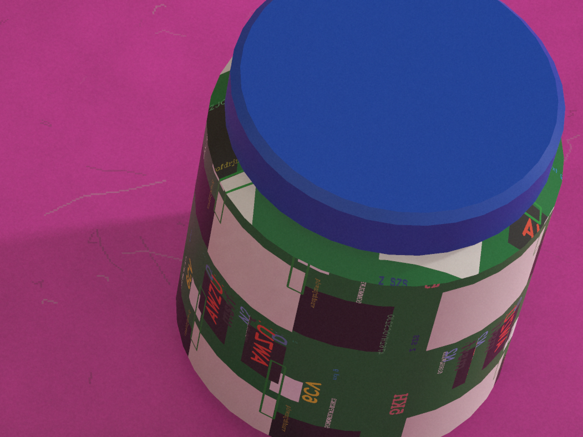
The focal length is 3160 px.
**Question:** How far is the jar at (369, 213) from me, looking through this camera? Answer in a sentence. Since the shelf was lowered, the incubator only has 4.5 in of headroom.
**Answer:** The distance between the lens and the jar at (369, 213) is 26.8 in.

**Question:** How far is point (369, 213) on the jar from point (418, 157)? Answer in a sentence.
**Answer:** The distance from point (369, 213) on the jar to point (418, 157) is 0.8 in.

